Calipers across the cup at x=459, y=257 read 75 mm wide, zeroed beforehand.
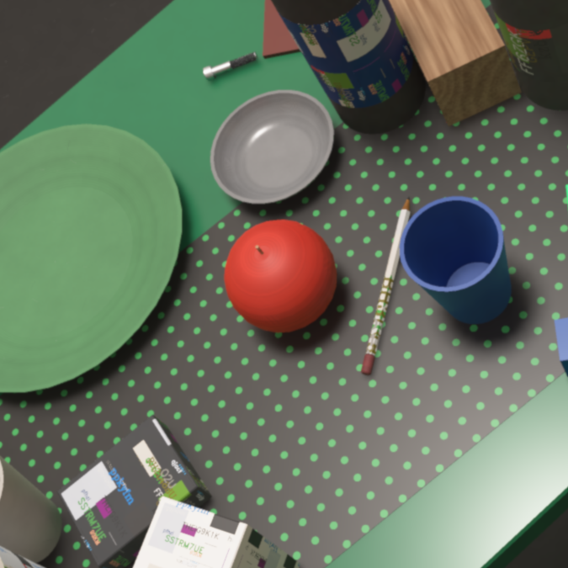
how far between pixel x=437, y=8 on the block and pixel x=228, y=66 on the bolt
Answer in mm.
167 mm

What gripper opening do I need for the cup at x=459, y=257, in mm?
75 mm

